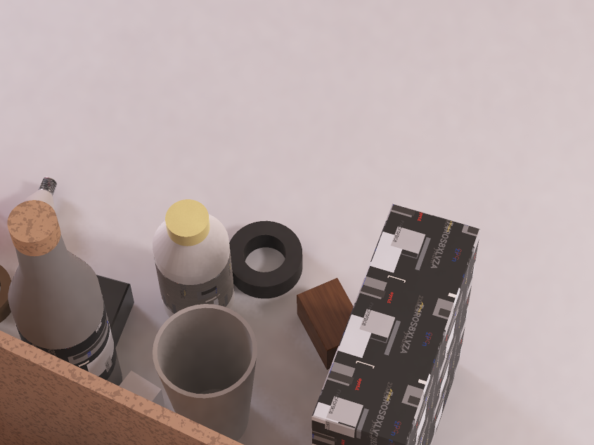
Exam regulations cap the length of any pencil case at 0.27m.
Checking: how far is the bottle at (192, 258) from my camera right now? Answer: 1.15m
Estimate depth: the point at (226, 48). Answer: 1.357m
